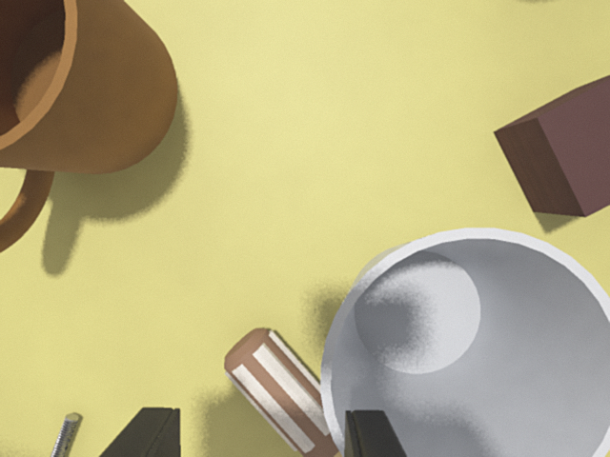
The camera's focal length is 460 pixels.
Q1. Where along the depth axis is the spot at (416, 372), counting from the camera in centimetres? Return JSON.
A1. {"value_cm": 20.6}

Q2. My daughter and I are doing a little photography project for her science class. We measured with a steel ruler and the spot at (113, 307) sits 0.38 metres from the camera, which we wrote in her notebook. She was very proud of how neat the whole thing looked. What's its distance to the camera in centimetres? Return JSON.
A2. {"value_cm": 38}

